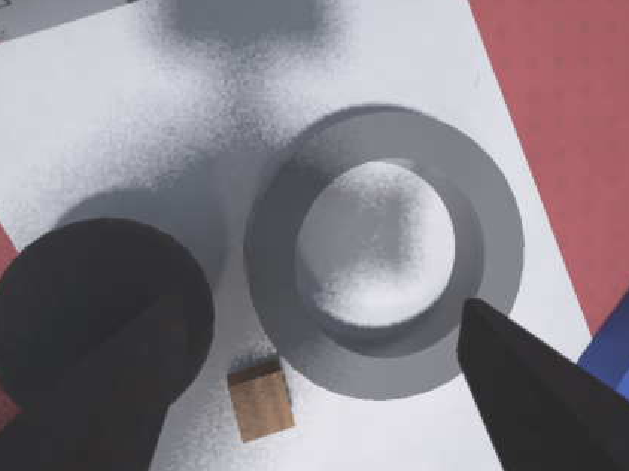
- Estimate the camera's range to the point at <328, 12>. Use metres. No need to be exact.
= 0.19
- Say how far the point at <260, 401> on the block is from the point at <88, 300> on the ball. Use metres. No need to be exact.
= 0.09
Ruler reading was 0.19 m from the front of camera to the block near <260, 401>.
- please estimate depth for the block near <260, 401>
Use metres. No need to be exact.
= 0.19
